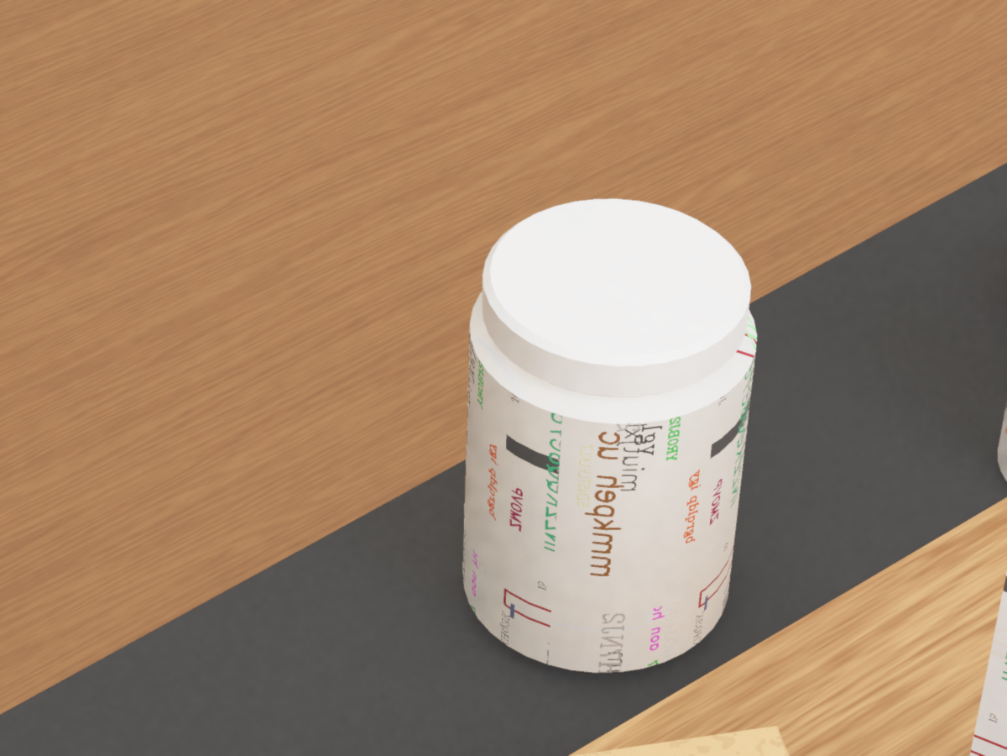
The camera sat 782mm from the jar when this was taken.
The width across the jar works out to 81mm.
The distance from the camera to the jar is 782mm.
